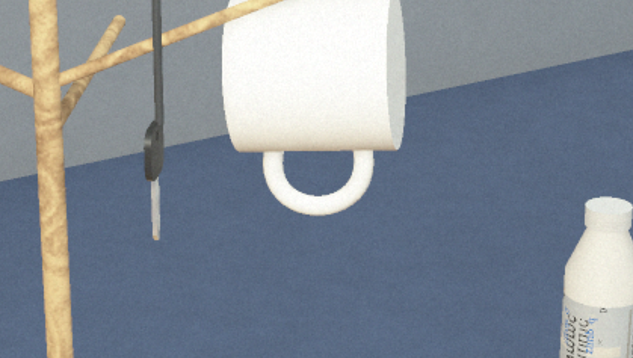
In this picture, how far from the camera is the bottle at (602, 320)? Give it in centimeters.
Approximately 119.2 cm.
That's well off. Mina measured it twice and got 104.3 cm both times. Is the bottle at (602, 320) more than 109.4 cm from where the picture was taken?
no
